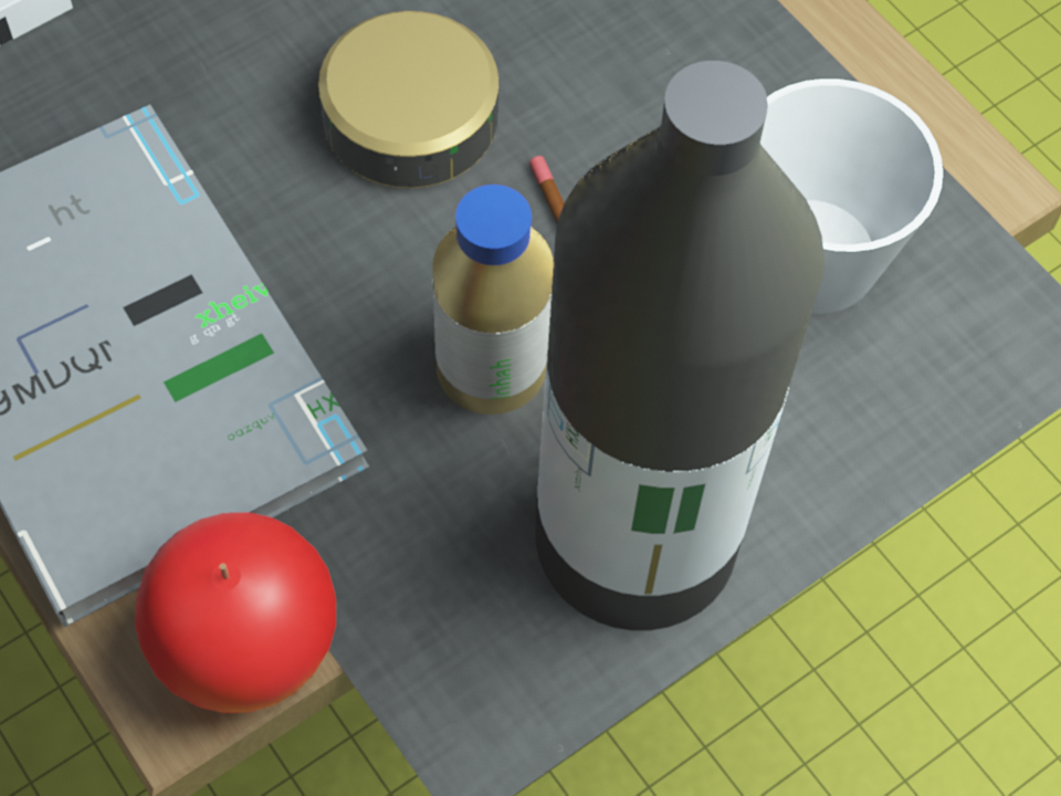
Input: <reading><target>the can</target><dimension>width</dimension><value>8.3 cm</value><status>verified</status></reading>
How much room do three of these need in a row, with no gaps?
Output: 24.9 cm
